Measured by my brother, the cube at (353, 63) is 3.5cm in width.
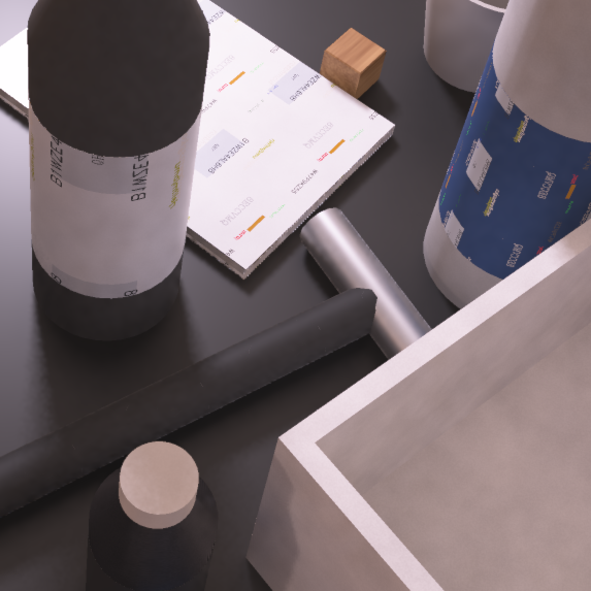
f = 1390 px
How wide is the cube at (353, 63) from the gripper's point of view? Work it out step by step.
Physical size = 3.5 cm (given)
No estimate is needed, so the answer is 3.5 cm.
